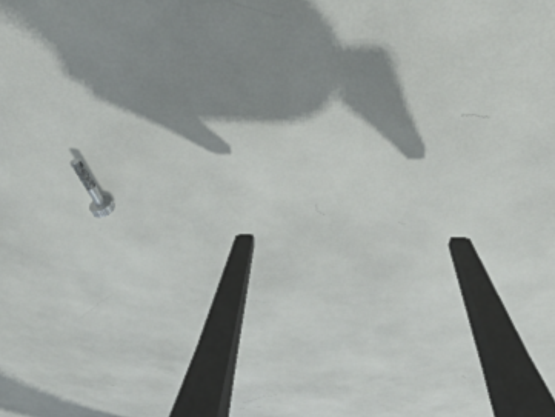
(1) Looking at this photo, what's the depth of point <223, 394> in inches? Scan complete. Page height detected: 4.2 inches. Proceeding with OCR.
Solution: 3.9
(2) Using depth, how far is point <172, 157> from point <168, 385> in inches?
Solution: 10
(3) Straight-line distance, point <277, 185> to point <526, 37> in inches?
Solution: 4
